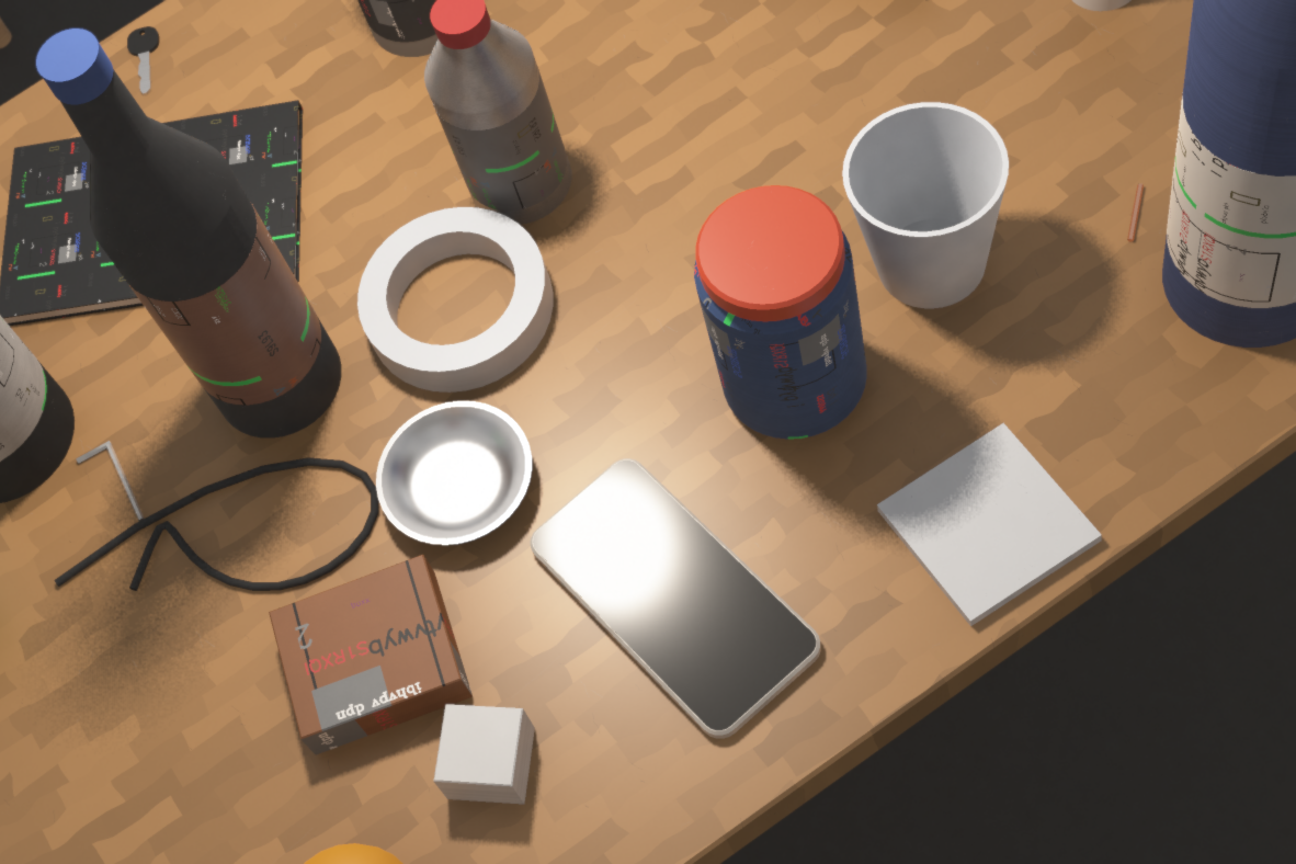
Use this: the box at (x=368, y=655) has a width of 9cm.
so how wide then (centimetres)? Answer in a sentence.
Width-wise, the box at (x=368, y=655) comes in at 9cm.
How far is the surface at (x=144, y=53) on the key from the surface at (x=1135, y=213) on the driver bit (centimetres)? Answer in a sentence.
Taking depth into account, the surface at (x=144, y=53) on the key and the surface at (x=1135, y=213) on the driver bit are 63cm apart.
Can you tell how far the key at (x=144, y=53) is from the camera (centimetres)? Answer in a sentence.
The distance from the camera to the key at (x=144, y=53) is 129.9cm.
